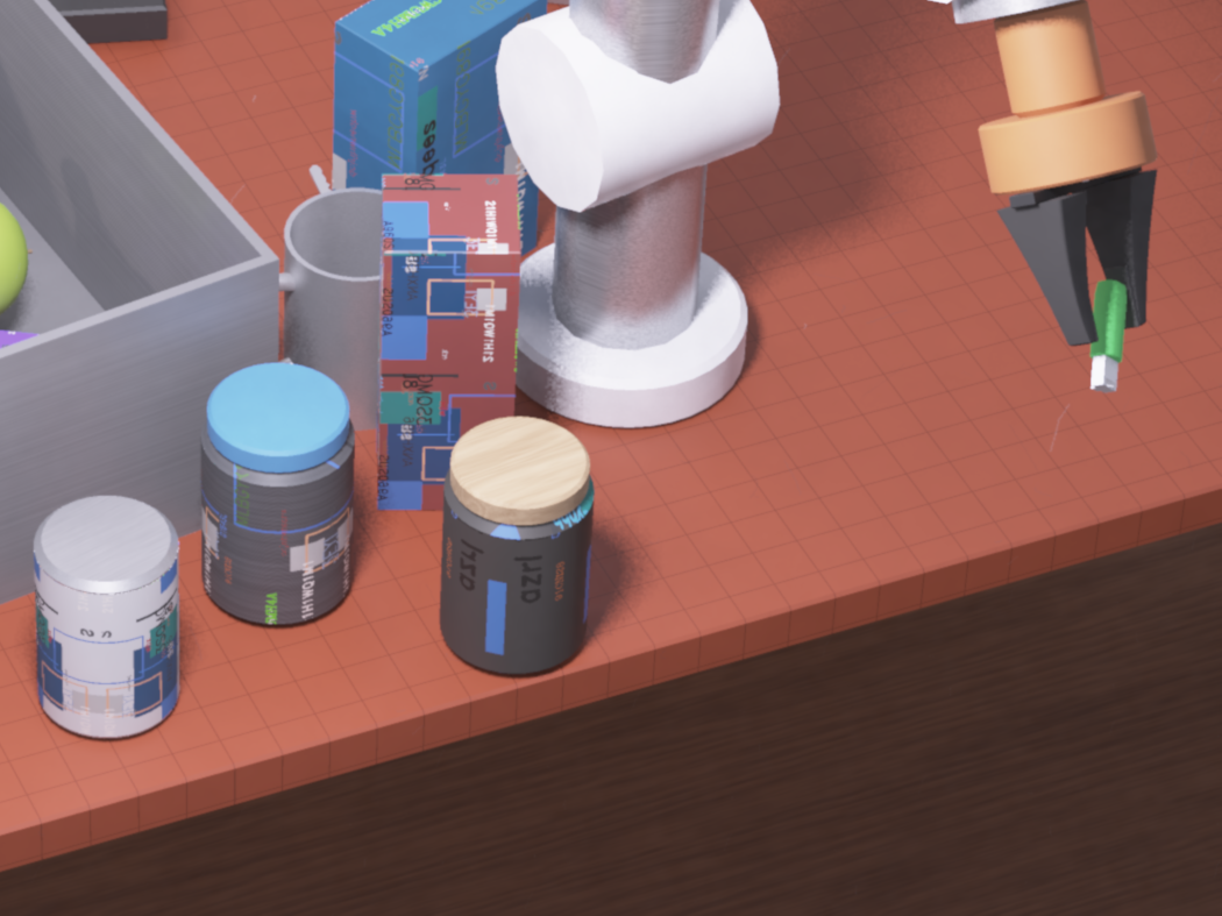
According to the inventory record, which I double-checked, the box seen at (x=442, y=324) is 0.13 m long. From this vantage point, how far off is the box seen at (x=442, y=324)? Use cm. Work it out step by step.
Physical size = 13.0 cm (your figure)
Edge pixels: (445, 478), (452, 175)
Size in the image = sqrt((452 - 445)^2 + (478 - 175)^2) = 303 px
Focal length ≈ 5770 px
Distance = focal length * physical size / size in the image = 5770 * 13.0 / 303 = 247.6 cm
